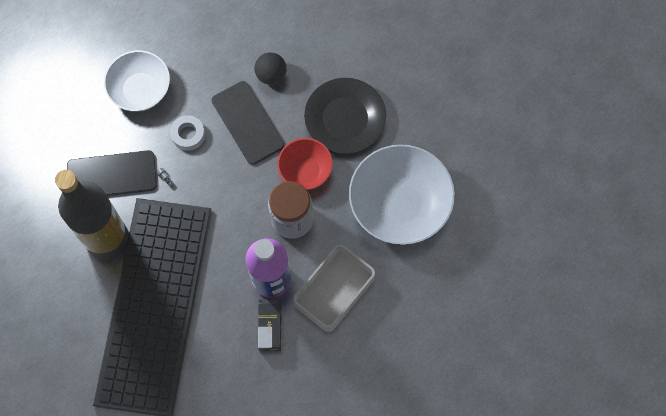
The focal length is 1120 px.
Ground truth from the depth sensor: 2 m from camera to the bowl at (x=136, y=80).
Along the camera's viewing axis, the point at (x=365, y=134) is 1.96 m out.
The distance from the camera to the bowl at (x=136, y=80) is 2 m.
